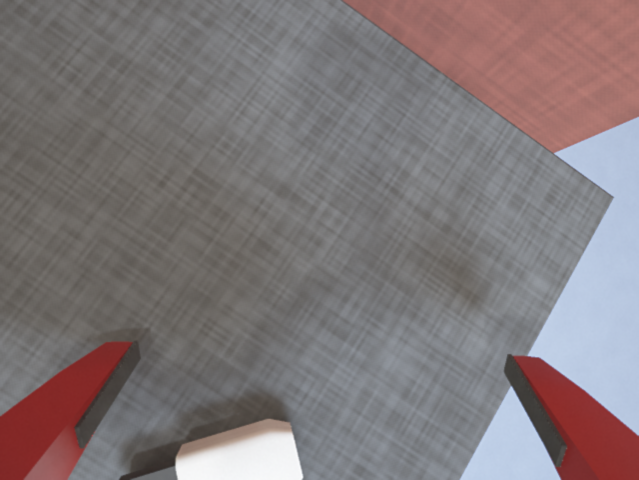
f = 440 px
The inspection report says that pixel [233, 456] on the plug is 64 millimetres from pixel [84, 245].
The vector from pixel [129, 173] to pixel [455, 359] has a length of 102 millimetres.
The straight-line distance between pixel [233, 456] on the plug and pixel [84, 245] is 64 millimetres.
